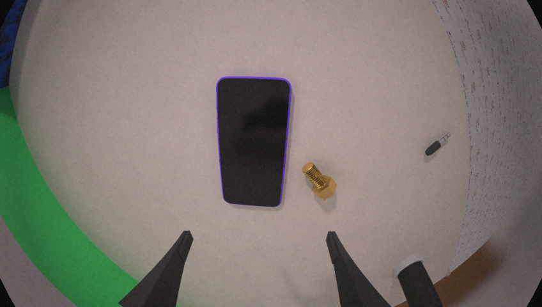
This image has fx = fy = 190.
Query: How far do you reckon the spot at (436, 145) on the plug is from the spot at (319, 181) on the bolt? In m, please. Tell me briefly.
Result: Close to 0.185 metres.
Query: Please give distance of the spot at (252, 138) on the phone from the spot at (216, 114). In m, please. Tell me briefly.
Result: Roughly 0.049 metres.
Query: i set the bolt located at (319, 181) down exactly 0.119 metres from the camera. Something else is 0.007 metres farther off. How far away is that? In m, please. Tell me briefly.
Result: That would be 0.126 metres.
